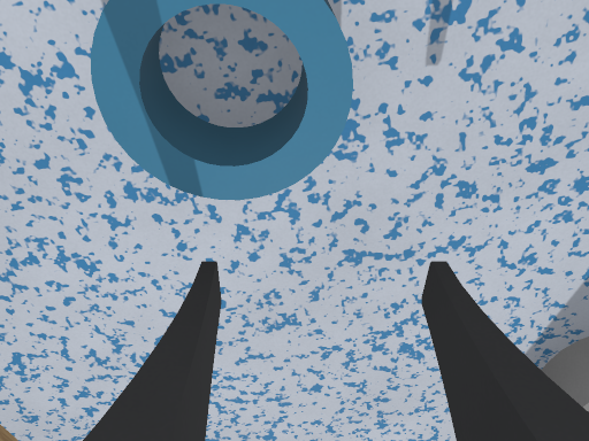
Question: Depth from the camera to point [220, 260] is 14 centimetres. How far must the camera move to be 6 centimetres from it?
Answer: It works out to 8 centimetres.

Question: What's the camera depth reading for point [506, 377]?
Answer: The camera sees point [506, 377] at a depth of 8 centimetres.

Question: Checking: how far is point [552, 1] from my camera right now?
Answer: The depth of point [552, 1] is 10 centimetres.

